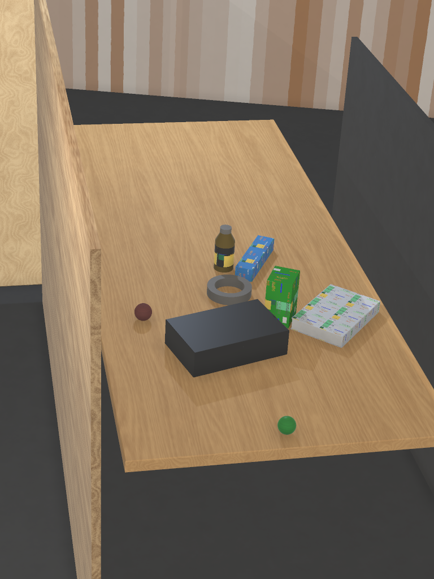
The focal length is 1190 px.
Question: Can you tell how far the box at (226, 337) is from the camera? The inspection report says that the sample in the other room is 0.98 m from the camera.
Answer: Around 2.7 m

